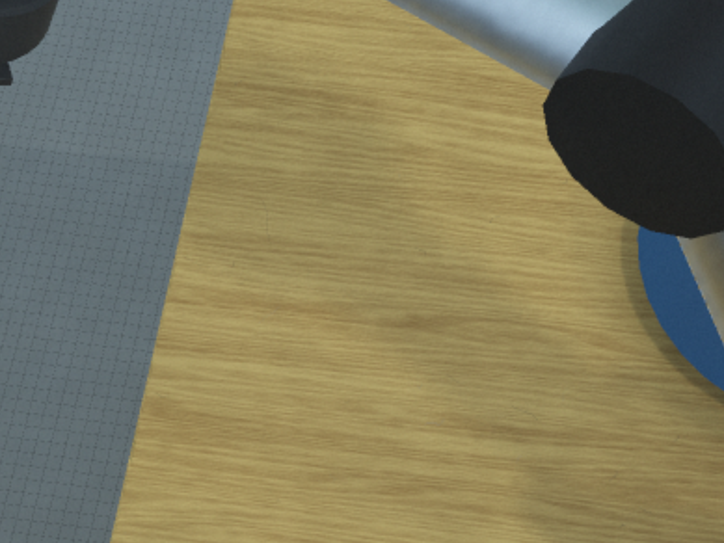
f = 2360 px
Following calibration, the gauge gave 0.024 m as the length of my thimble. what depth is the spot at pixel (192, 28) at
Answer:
2.322 m
